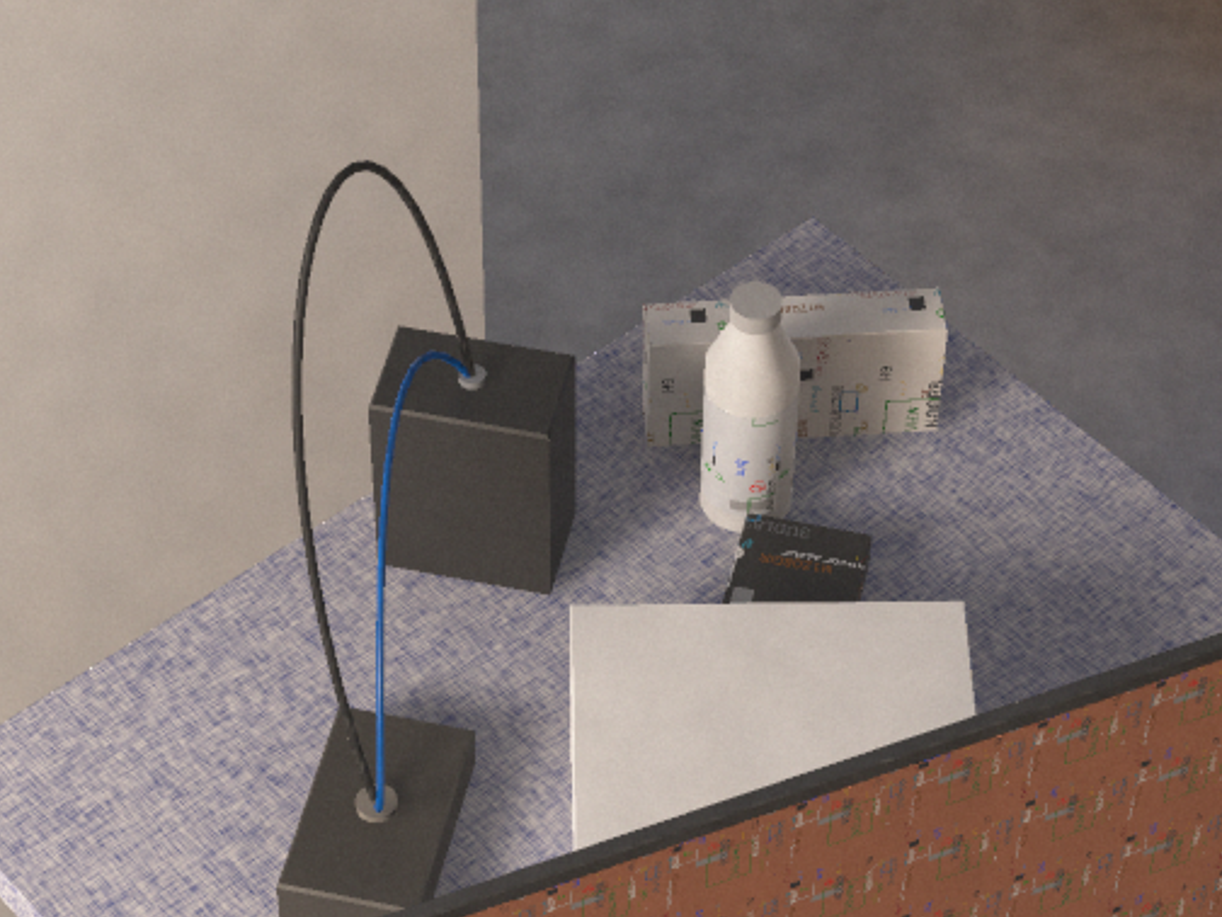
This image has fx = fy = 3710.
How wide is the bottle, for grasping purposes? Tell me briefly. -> Somewhere near 0.2 feet.
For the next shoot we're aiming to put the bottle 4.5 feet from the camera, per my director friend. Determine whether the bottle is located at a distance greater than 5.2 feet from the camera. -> yes
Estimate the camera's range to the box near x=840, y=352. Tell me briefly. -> About 7.3 feet.
